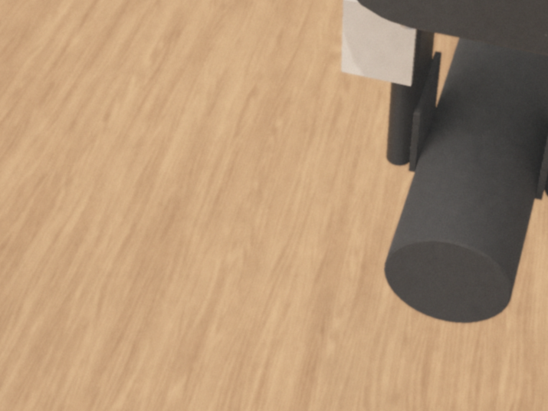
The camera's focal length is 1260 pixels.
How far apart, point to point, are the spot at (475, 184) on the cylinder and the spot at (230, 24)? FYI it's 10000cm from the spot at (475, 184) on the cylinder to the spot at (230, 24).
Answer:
That 10000cm doesn't fit this picture. I'd estimate 236.1cm.
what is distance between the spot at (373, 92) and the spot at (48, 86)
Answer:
about 63.1cm
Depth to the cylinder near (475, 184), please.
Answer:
about 28.3cm
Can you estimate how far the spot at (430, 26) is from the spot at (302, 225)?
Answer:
about 181.3cm
